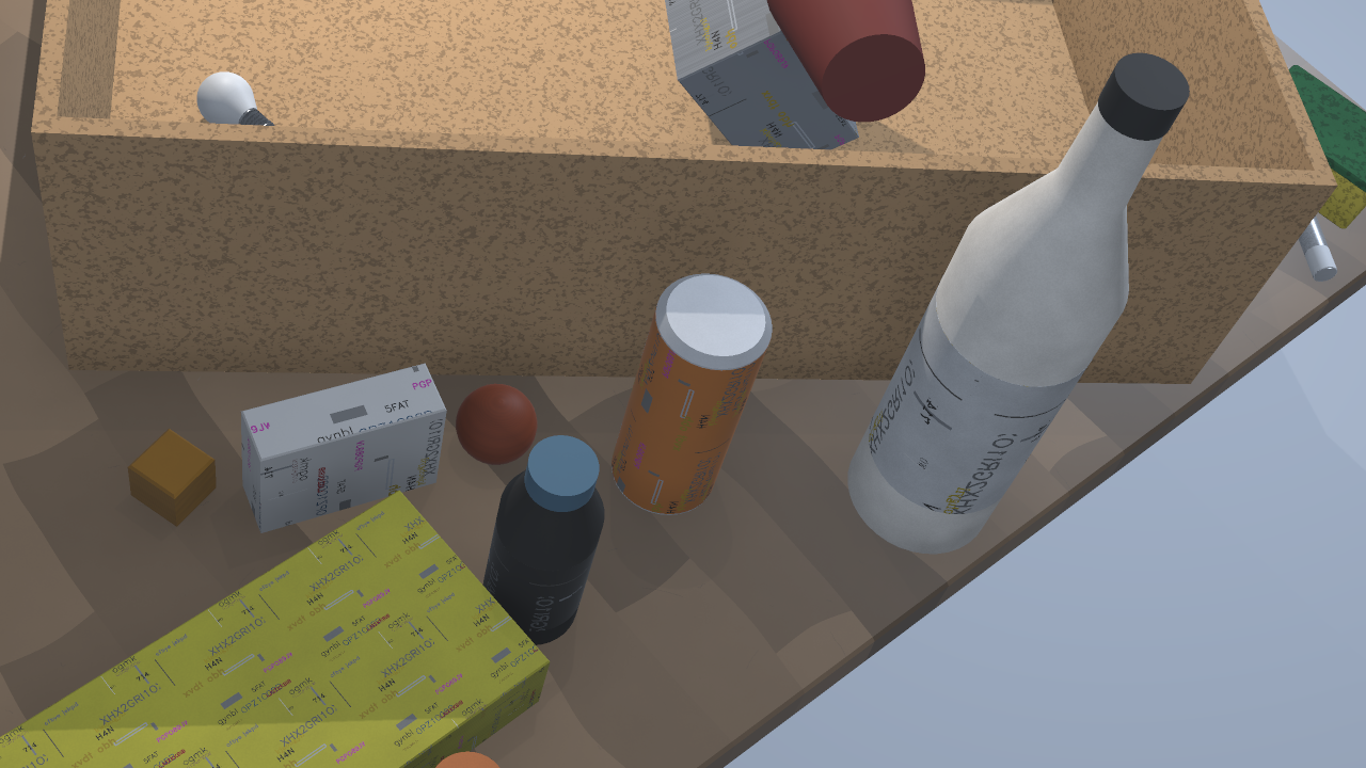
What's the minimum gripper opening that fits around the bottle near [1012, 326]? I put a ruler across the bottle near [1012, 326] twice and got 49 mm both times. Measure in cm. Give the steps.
Physical size: about 4.9 cm, as given
No estimate is needed, so the answer is 4.9 cm.
